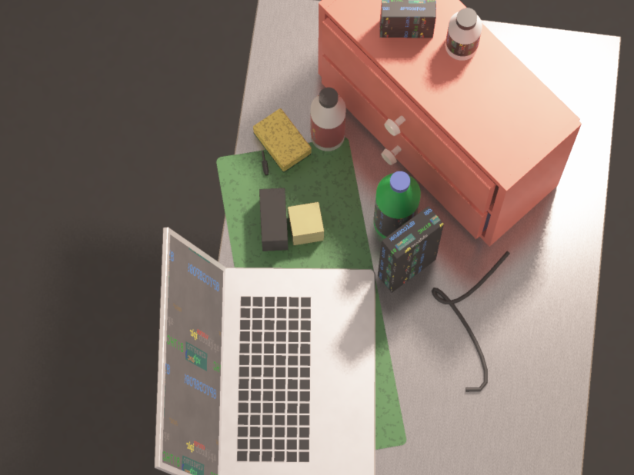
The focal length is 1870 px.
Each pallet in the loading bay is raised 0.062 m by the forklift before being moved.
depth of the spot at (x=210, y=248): 3.9 m
